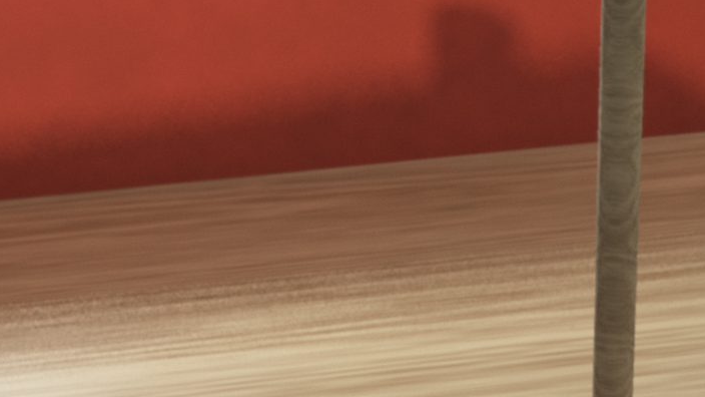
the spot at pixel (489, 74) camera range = 45.5 in
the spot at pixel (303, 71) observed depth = 44.5 in
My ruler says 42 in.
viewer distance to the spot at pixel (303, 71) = 42 in
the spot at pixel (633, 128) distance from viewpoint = 20.4 in
